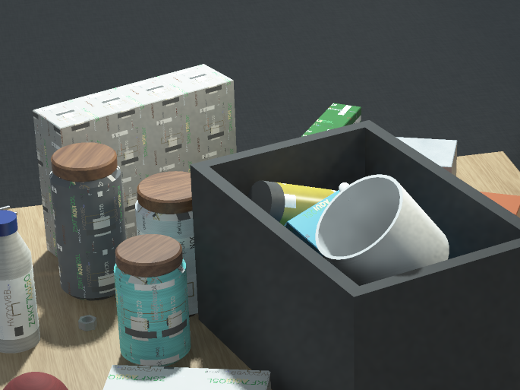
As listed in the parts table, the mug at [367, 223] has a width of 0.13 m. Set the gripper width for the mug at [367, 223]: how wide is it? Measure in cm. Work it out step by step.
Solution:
True size = 13.0 cm (as stated)
There's nothing to calculate: the width is 13.0 cm.
